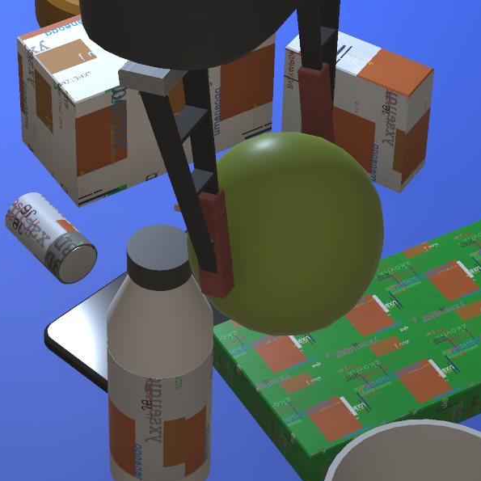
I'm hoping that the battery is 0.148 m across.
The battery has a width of 0.026 m.
